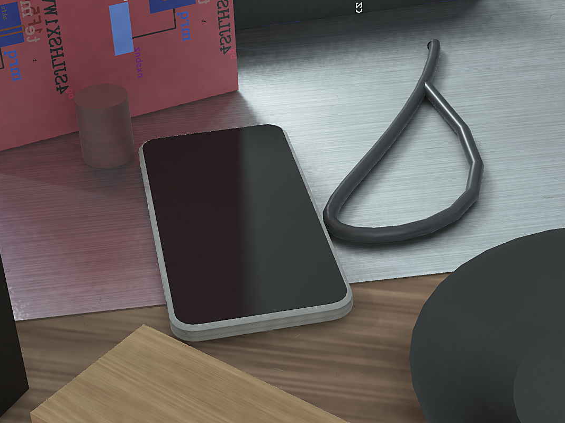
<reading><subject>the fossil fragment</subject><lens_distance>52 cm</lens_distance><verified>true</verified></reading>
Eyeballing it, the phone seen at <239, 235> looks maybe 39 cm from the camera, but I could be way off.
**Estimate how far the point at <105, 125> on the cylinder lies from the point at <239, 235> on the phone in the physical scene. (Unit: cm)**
9.5 cm

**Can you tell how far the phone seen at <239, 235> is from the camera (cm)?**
47.7 cm

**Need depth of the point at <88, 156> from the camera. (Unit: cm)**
54.1 cm

